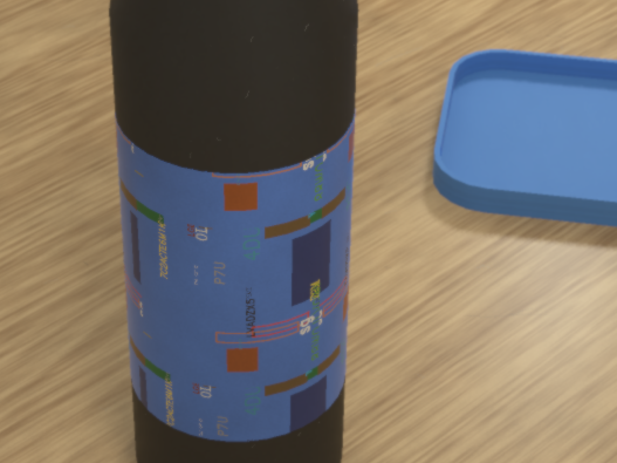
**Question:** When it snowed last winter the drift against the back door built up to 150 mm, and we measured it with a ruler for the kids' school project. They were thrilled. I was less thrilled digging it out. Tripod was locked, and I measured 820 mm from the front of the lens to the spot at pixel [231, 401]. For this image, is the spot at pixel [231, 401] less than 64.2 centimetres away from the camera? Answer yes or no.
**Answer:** No.

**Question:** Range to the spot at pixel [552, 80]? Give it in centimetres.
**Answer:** 118.8 centimetres.

